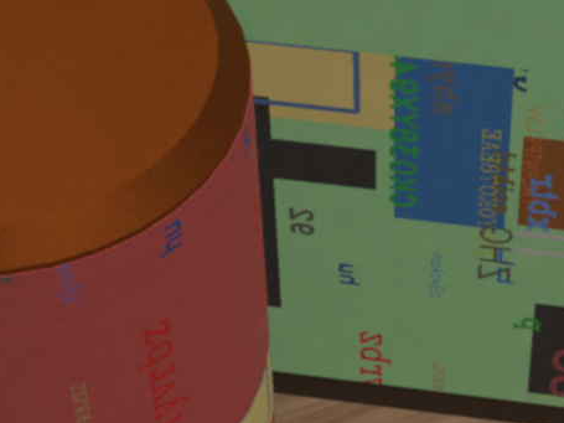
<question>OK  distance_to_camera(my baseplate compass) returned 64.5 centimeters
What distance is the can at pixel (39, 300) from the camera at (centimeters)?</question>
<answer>25.7 centimeters</answer>
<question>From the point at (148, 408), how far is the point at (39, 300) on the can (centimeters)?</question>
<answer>3.1 centimeters</answer>
